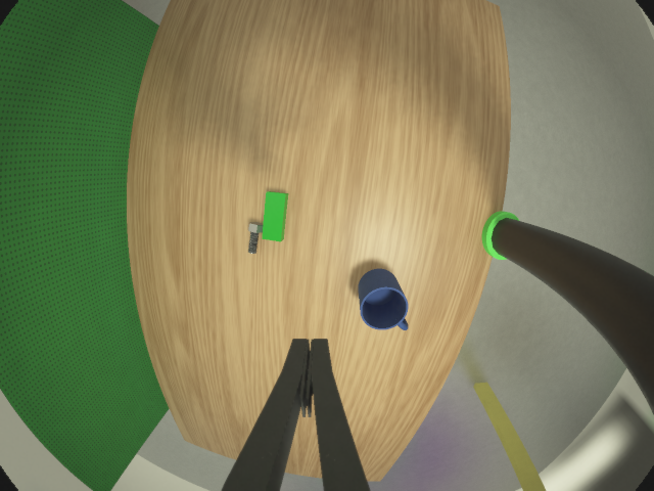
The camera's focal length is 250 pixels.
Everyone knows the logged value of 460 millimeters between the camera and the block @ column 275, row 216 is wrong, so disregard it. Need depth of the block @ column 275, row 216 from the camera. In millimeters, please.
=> 392 millimeters
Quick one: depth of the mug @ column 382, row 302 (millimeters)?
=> 429 millimeters
